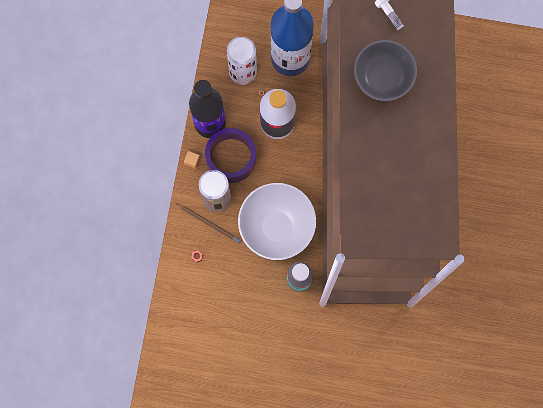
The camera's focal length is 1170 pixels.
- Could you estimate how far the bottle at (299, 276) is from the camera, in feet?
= 6.8
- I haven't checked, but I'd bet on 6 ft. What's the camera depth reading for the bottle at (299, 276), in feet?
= 6.8
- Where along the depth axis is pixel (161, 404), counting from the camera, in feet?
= 7
